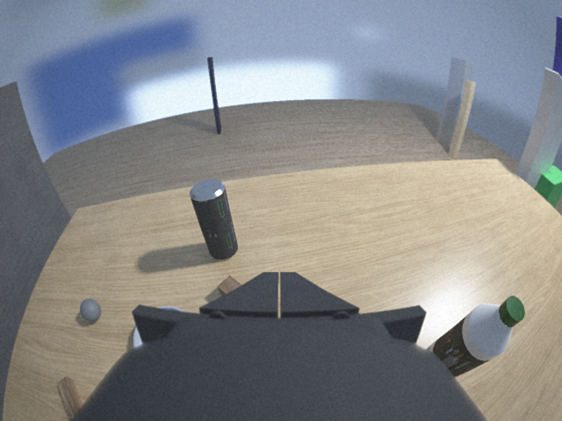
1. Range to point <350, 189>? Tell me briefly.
Somewhere near 53.5 cm.
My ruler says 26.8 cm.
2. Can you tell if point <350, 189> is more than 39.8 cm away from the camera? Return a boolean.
False
